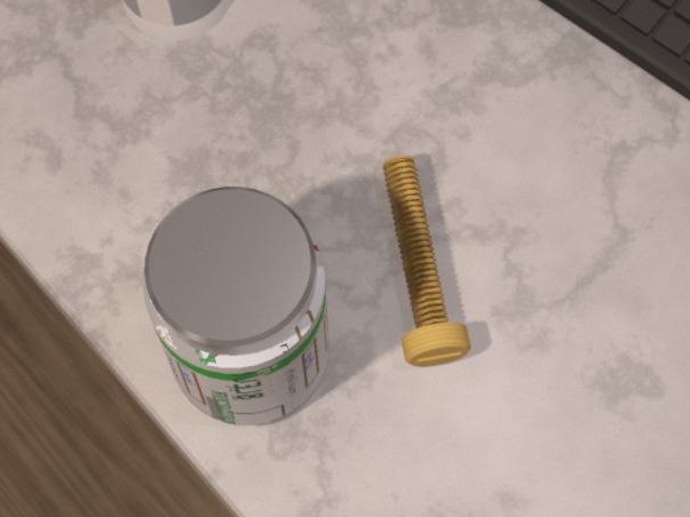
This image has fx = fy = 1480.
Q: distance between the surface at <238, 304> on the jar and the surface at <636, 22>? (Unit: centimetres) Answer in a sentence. As the crow flies, the surface at <238, 304> on the jar to the surface at <636, 22> is 27.5 cm.
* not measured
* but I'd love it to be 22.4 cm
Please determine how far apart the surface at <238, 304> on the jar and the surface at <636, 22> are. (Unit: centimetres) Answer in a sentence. Taking depth into account, the surface at <238, 304> on the jar and the surface at <636, 22> are 27.5 cm apart.
